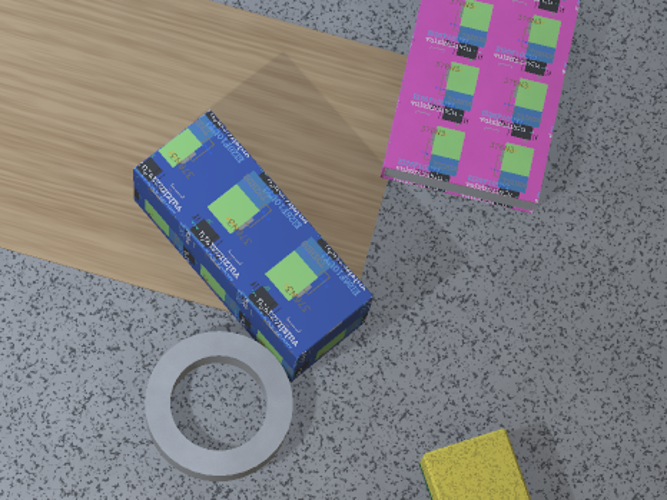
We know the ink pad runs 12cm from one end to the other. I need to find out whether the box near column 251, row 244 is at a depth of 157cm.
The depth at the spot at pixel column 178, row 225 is 168cm.
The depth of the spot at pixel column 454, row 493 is 167cm.
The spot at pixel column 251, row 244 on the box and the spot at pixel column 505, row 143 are 24cm apart.
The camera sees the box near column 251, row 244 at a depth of 167cm.
